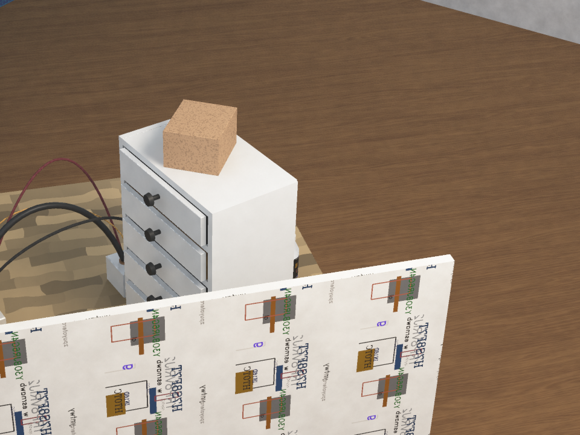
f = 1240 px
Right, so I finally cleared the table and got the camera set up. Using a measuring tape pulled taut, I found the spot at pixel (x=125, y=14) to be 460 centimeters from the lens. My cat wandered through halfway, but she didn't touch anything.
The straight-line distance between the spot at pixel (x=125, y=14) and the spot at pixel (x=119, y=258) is 256 centimeters.
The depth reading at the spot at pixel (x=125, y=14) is 460 centimeters.
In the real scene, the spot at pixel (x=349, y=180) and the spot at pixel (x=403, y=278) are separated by 203 centimeters, point to point.
